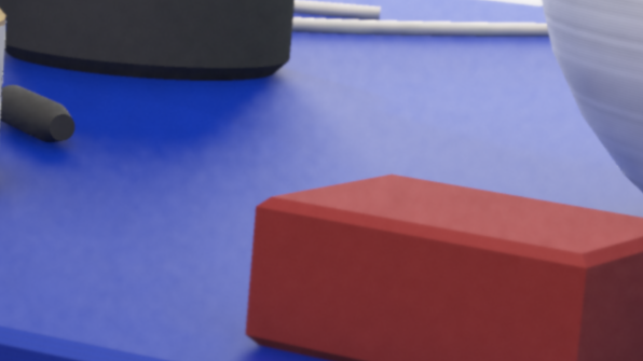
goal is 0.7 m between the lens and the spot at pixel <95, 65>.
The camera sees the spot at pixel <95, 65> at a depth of 0.632 m.
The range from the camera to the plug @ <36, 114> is 0.507 m.
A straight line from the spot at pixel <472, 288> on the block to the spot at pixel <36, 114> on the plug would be 0.204 m long.
